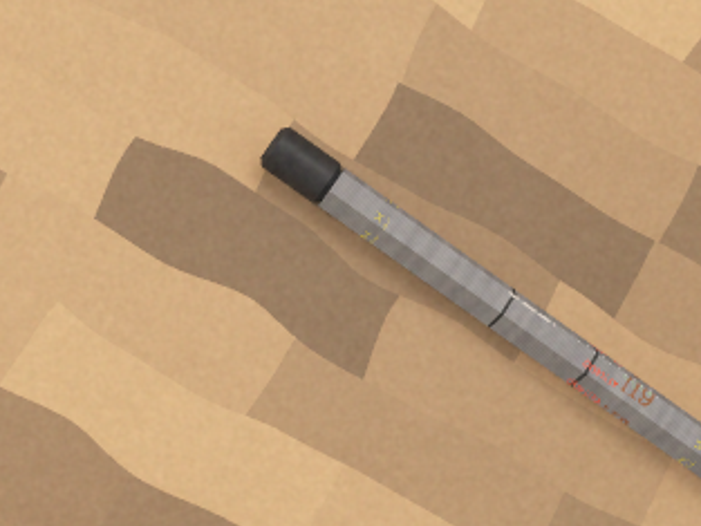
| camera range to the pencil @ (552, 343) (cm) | 20.8 |
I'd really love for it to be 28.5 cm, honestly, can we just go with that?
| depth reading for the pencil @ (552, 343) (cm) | 20.8 |
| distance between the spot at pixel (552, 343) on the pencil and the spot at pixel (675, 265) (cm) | 3.1 |
